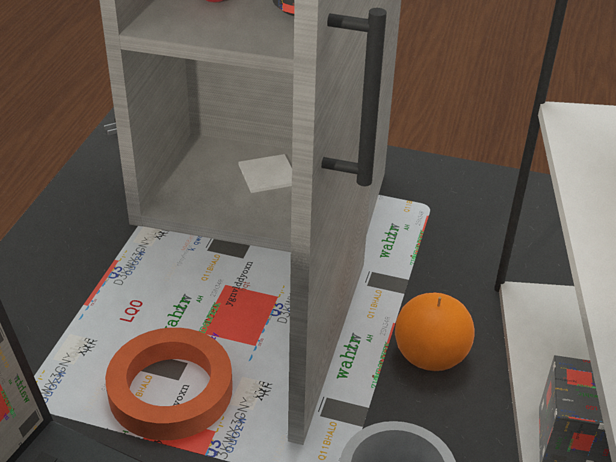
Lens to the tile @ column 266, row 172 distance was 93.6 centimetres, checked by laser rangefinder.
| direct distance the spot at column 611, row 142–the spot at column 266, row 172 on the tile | 37.7 centimetres |
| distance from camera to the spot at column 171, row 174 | 93.6 centimetres |
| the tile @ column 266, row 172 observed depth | 93.6 centimetres |
